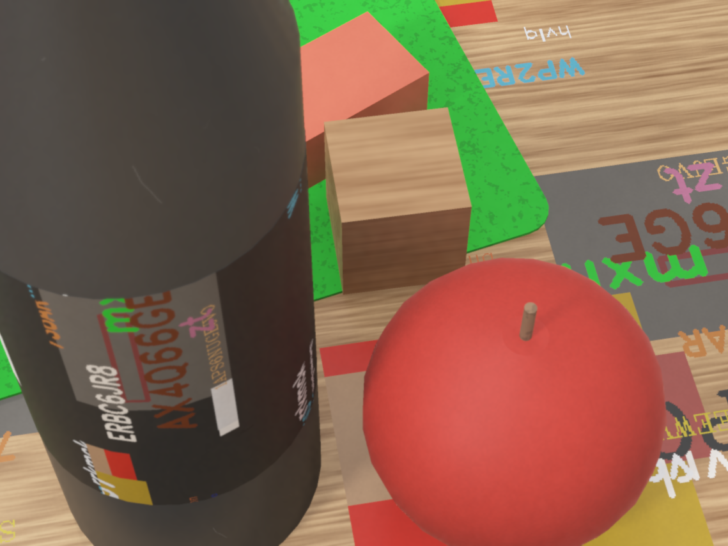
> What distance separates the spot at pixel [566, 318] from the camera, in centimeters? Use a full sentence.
Measured from the camera, the spot at pixel [566, 318] is 28.3 cm away.
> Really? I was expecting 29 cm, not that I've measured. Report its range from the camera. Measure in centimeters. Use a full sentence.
In camera coordinates, the spot at pixel [566, 318] has a depth of 28.3 cm.
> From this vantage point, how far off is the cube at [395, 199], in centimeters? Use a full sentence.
The distance from the camera to the cube at [395, 199] is 33.2 cm.
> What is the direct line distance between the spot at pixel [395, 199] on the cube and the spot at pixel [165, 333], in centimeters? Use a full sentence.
The vector from the spot at pixel [395, 199] on the cube to the spot at pixel [165, 333] has a length of 11.5 cm.
